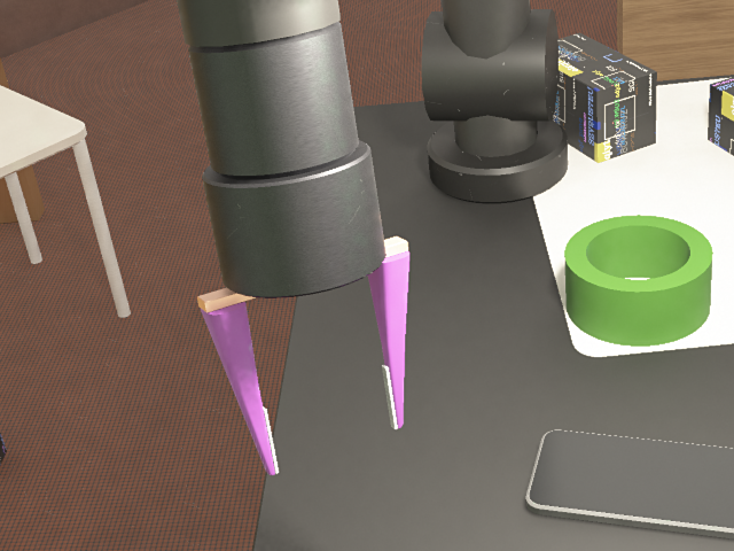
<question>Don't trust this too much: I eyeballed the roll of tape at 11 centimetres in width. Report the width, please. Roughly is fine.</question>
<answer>Just about 10 centimetres.</answer>
